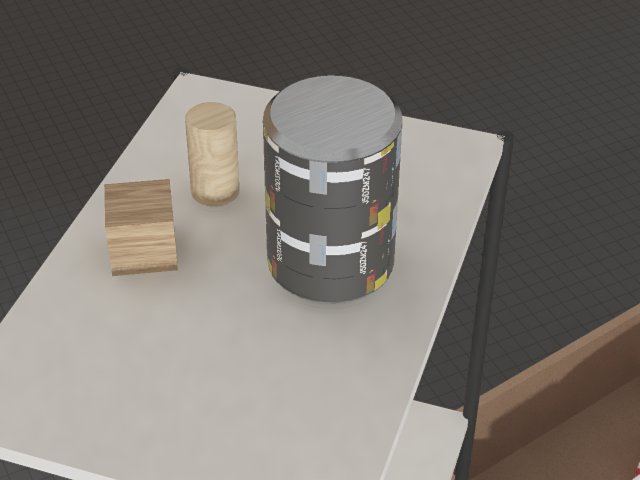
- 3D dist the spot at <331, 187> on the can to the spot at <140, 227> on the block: 12 cm
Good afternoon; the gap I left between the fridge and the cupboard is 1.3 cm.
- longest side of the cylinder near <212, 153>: 6 cm
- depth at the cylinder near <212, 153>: 76 cm
